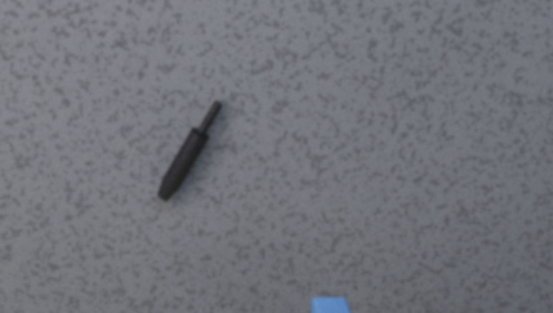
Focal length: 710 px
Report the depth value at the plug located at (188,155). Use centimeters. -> The plug located at (188,155) sits about 26 cm away.
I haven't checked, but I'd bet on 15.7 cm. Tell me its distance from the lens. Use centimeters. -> Roughly 26 cm from the viewpoint.
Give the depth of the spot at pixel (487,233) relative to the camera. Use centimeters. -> 29.8 cm from the camera.
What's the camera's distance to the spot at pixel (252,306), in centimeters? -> It's 30.1 cm away.
